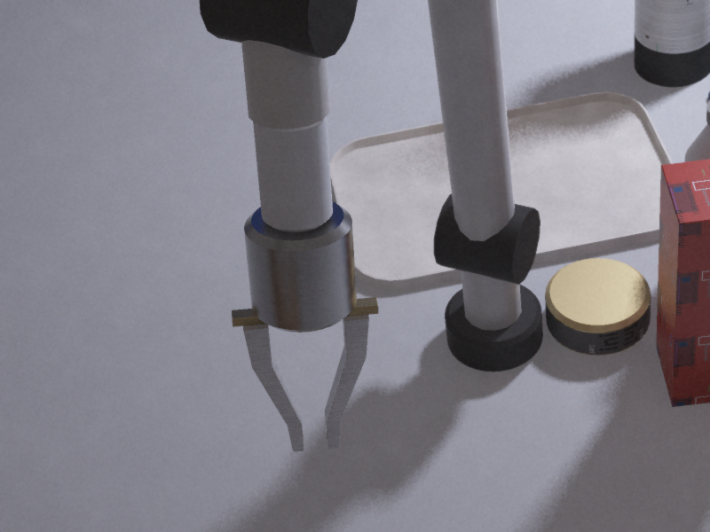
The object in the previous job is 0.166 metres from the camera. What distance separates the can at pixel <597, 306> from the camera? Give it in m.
The depth is 1.262 metres.

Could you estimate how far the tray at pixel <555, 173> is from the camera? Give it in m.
I'd say 1.433 metres.

